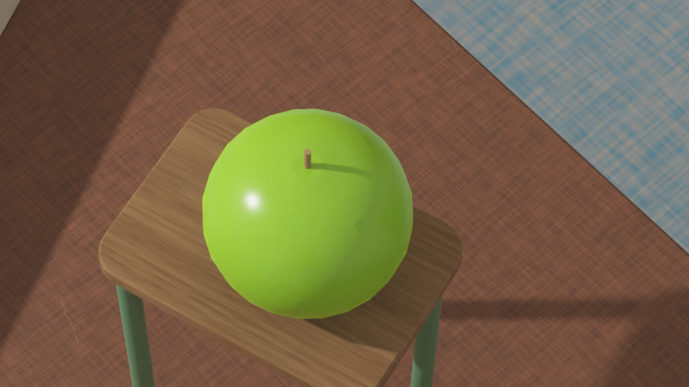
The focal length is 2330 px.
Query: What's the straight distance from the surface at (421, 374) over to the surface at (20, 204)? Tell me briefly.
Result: Close to 8.6 in.
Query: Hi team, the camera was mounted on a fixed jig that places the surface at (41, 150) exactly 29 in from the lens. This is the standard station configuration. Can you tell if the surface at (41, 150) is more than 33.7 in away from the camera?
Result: No
